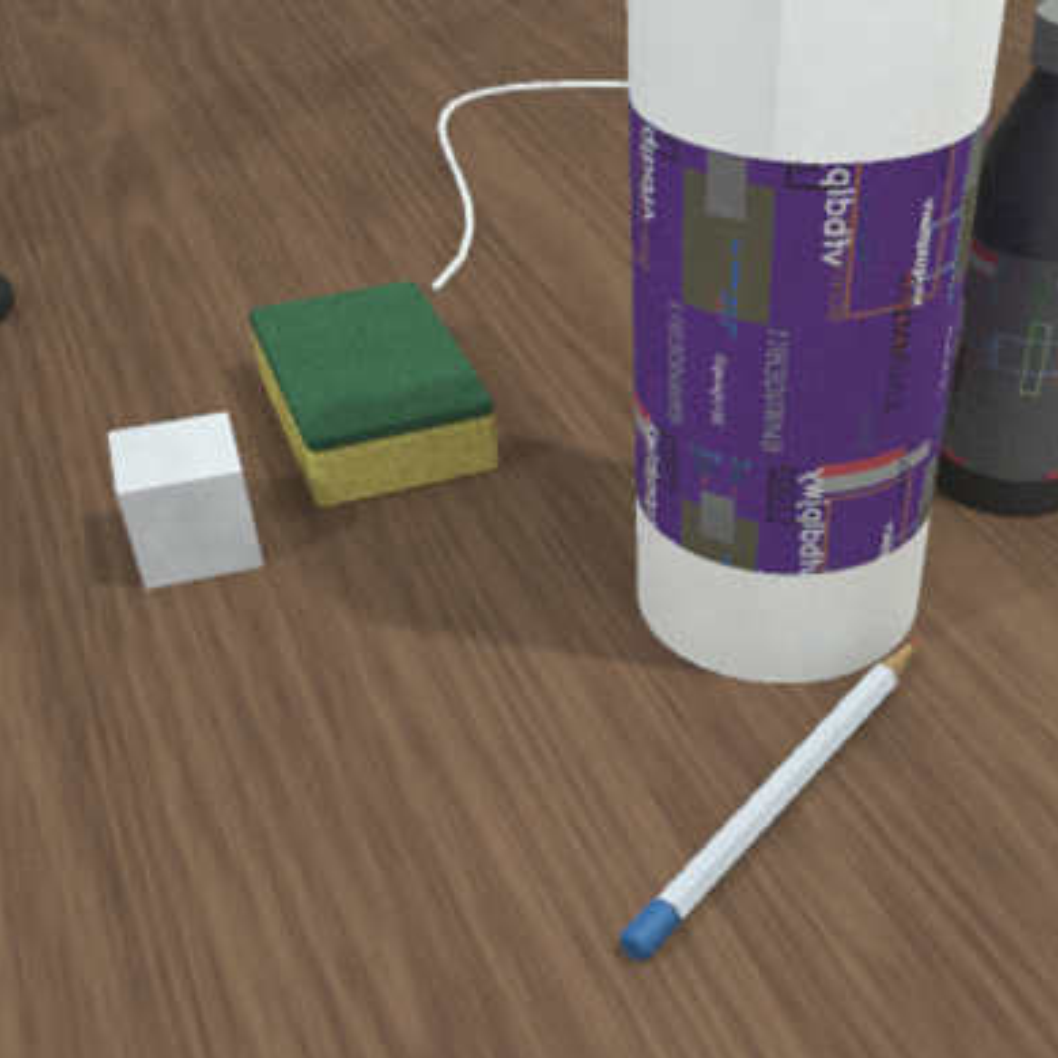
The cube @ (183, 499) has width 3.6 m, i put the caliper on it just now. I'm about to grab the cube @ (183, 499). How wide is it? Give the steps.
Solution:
3.6 m can't be right, so I'll go by the picture.
Distance ~ 43.0 cm
Edge pixels: (122, 514), (244, 485)
Size in the image = sqrt((244 - 122)**2 + (514 - 485)**2) = 125 px
Focal length ~ 1420 px
True size = distance * size in the image / focal length = 43.0 * 125 / 1420 = 3.8 cm
